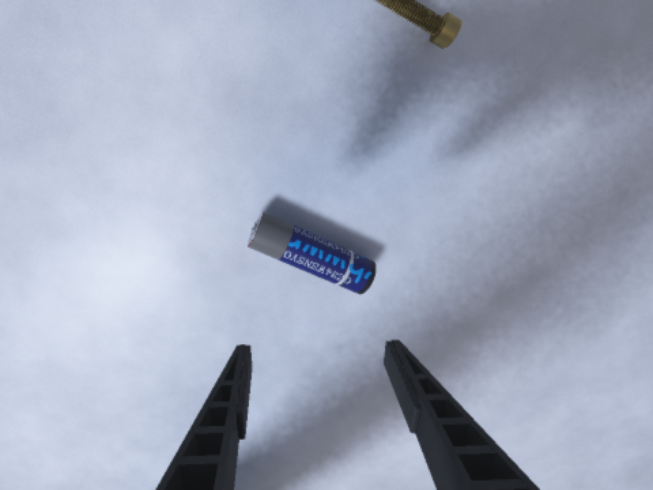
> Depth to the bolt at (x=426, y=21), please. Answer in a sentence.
The camera sees the bolt at (x=426, y=21) at a depth of 0.155 metres.
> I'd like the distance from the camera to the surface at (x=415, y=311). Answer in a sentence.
In camera coordinates, the surface at (x=415, y=311) has a depth of 0.227 metres.
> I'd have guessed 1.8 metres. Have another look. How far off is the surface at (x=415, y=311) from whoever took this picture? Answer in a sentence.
In camera coordinates, the surface at (x=415, y=311) has a depth of 0.227 metres.
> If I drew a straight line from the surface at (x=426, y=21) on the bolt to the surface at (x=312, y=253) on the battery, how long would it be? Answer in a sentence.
The segment joining the surface at (x=426, y=21) on the bolt and the surface at (x=312, y=253) on the battery has a length of 0.117 metres.
